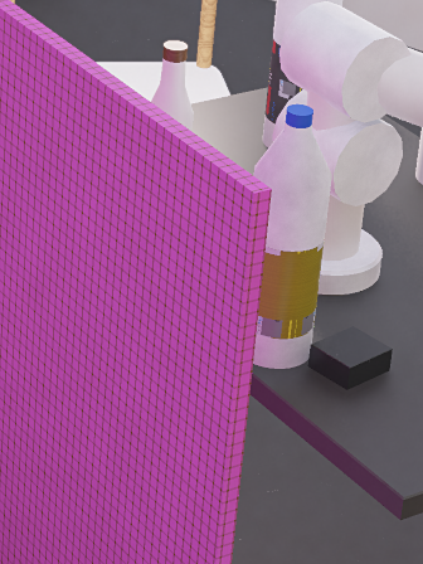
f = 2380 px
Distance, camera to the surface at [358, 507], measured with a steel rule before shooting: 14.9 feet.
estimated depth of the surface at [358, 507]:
14.9 feet
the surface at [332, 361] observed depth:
10 feet
